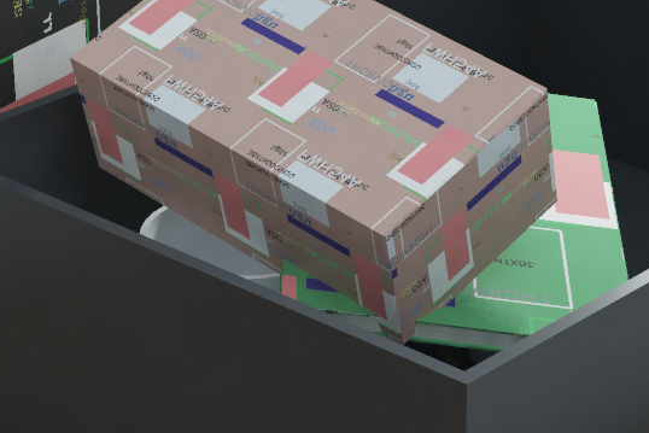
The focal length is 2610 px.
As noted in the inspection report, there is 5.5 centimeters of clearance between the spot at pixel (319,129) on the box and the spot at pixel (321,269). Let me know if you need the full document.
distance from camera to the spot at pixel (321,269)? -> The depth is 101.9 centimeters.
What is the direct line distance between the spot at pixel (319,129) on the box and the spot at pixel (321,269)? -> It comes to 5.5 centimeters.
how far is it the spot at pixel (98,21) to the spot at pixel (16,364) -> I get 18.3 centimeters.
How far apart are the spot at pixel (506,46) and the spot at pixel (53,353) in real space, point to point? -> It comes to 38.5 centimeters.
